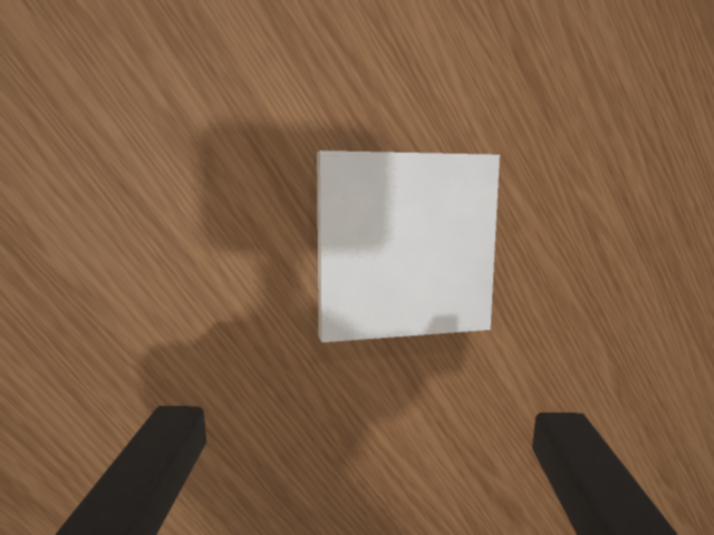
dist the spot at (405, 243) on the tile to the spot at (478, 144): 2 inches
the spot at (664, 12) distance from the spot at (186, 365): 11 inches
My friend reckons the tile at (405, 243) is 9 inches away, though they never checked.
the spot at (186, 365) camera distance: 8 inches
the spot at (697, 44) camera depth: 9 inches
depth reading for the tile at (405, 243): 8 inches
